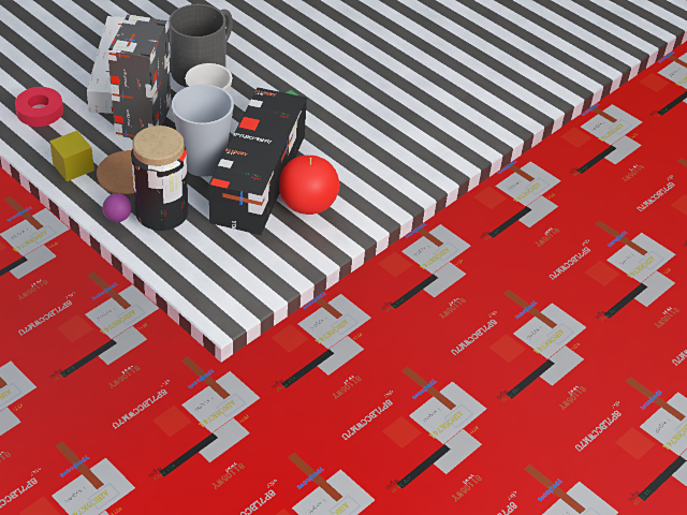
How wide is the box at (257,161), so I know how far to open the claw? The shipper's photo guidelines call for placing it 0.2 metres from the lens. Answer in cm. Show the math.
Distance from the camera: about 173.3 cm
Opposite edges: (227, 146), (281, 170)
Size in pixels = sqrt((281 - 227)^2 + (170 - 146)^2) = 59 px
Focal length: about 1270 px
Actual size = distance from the camera * size in pixels / focal length = 173.3 * 59 / 1270 = 8.1 cm
